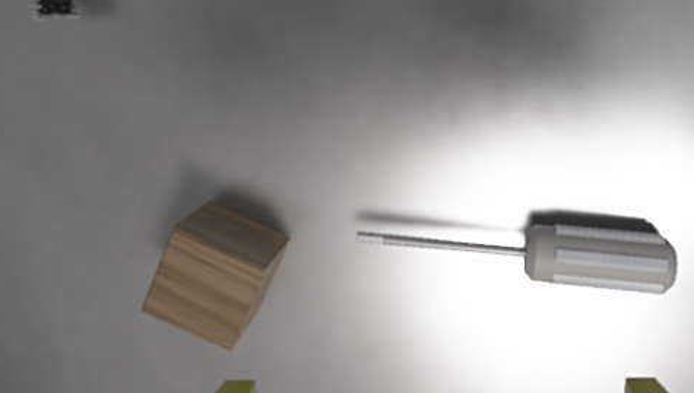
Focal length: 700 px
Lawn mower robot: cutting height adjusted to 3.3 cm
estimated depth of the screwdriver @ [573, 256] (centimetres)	24
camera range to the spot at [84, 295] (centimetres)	31
